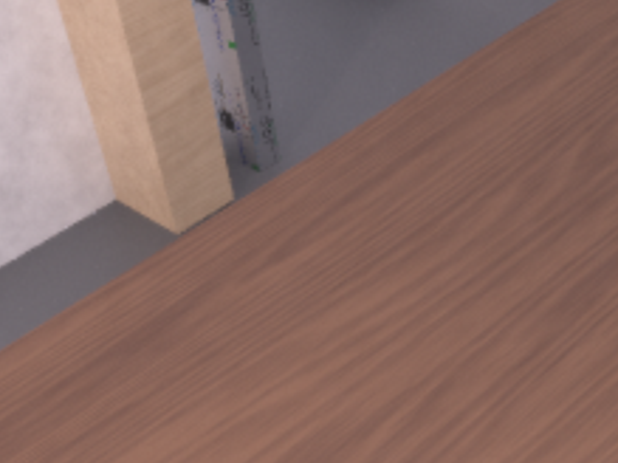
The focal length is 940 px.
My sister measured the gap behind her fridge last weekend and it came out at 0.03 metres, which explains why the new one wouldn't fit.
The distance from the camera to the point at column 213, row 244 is 0.6 metres.
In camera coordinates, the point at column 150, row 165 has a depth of 1.62 metres.
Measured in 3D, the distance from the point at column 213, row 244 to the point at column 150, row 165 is 1.05 metres.
